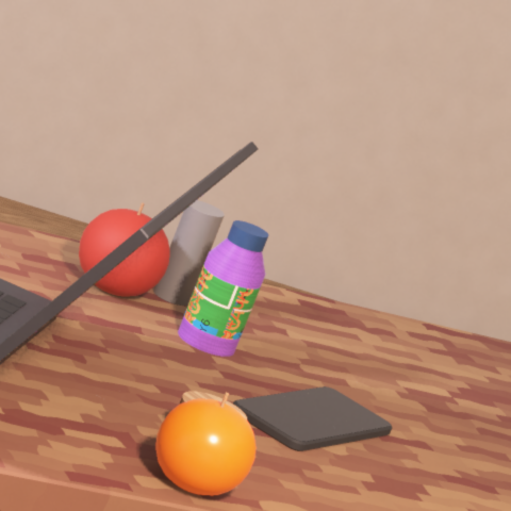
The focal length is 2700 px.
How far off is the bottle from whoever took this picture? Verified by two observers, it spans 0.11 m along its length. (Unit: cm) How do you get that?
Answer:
Physical span: about 11.0 cm (as stated)
Endpoints: (202, 350), (252, 225)
Span in the image = sqrt((252 - 202)^2 + (350 - 225)^2) = 135 px
Depth = focal length * physical span / span in the image = 2700 * 11.0 / 135 = 220.0 cm
